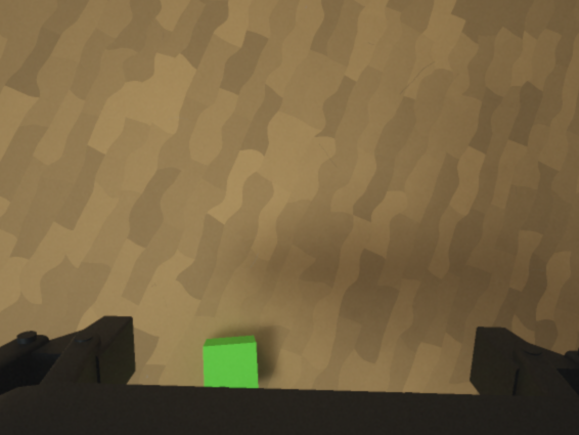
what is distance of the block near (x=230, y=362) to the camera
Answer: ~22.2 centimeters
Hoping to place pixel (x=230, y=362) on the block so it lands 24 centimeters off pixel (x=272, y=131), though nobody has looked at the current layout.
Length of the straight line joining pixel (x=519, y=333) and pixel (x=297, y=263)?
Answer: ~15.7 centimeters
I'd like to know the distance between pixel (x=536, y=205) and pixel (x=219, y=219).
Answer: ~22 centimeters
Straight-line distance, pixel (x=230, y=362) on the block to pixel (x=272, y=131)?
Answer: ~14.6 centimeters
